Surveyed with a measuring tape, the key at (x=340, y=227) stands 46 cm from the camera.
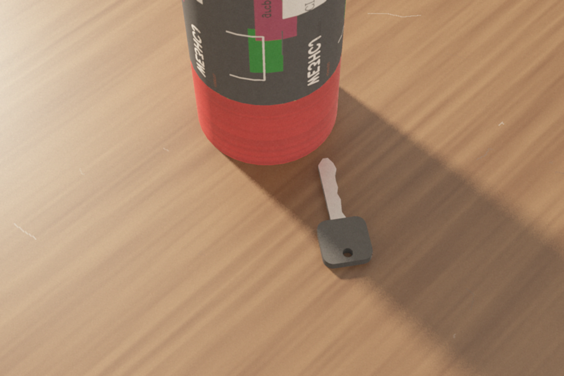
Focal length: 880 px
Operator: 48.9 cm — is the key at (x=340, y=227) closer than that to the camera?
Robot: Yes
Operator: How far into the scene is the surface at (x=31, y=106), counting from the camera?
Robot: About 51.1 cm
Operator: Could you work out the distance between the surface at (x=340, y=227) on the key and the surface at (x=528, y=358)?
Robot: About 11.3 cm
